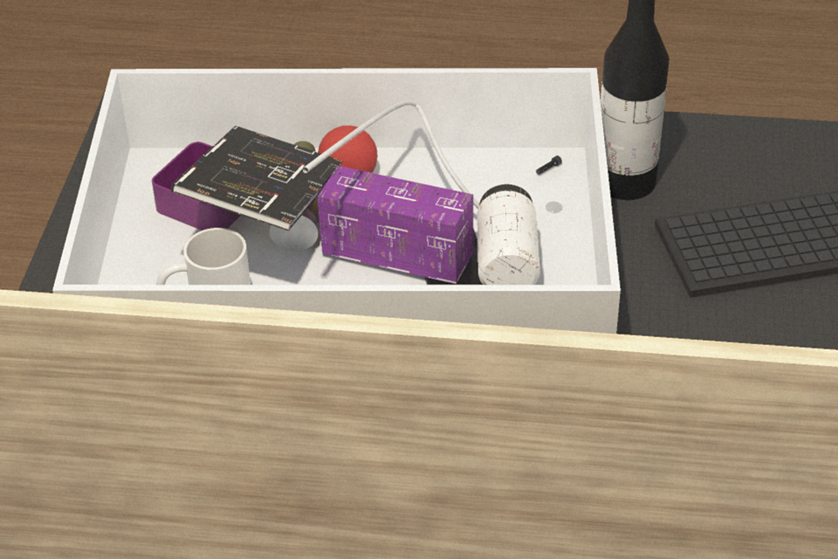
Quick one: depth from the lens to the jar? 1.83 meters
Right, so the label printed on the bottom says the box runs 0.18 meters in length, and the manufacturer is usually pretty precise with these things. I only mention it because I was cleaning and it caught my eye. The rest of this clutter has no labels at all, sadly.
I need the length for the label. 0.18 meters
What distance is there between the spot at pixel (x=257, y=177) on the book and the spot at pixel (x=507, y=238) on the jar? 0.29 meters
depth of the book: 1.84 meters
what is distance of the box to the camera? 1.84 meters
